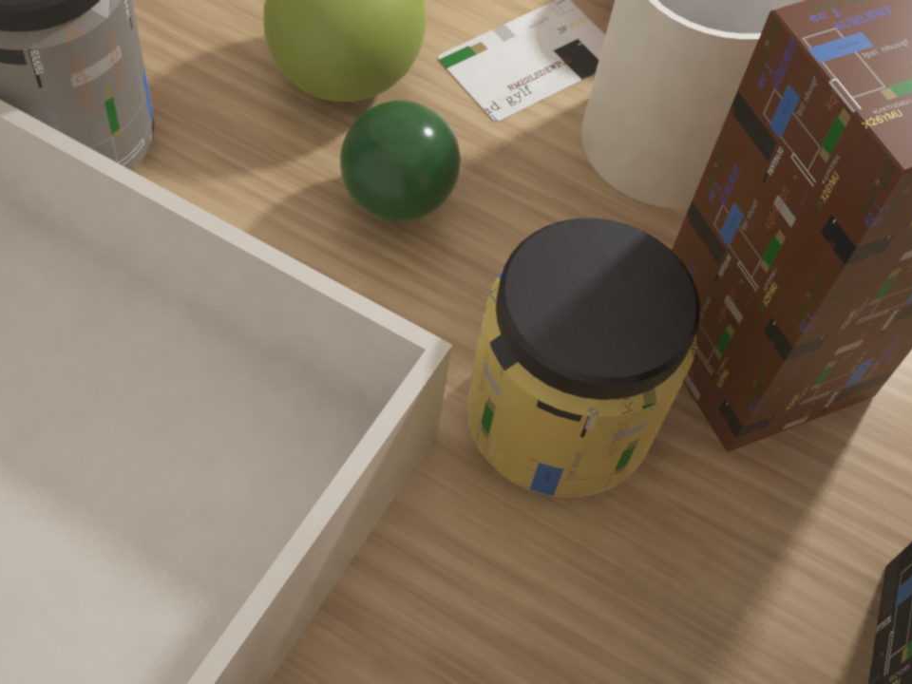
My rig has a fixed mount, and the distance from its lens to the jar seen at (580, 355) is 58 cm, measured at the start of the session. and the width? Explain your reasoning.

Distance from the camera: about 58.0 cm (your figure)
Edge pixels: (485, 310), (671, 403)
Apparent size = sqrt((671 - 485)^2 + (403 - 310)^2) = 208 px
Focal length: about 1230 px
Physical size = distance from the camera * apparent size / focal length = 58.0 * 208 / 1230 = 9.8 cm
